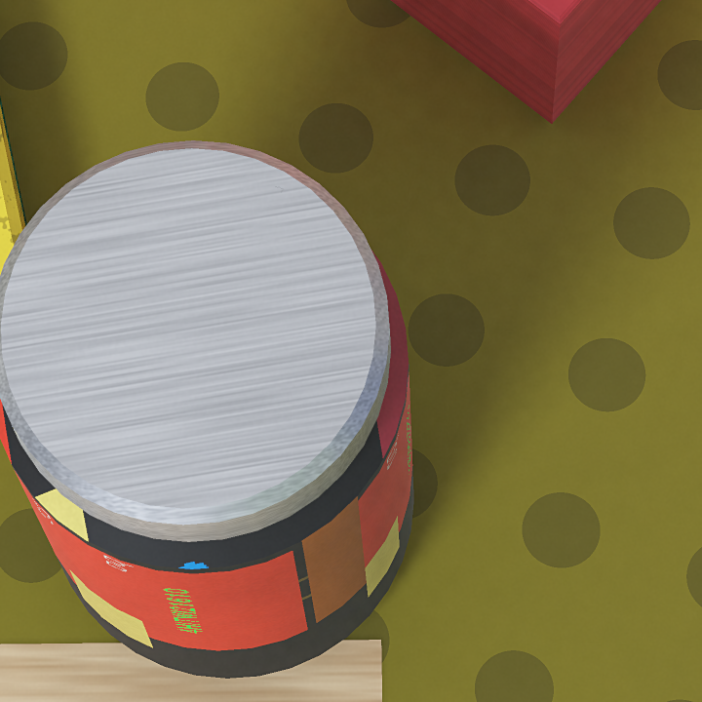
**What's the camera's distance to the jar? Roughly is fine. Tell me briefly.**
Seen from the camera, the jar lies at a depth of 50 centimeters.

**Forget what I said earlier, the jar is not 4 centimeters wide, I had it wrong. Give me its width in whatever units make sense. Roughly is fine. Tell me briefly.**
The span of the jar from edge to edge is 6 centimeters.

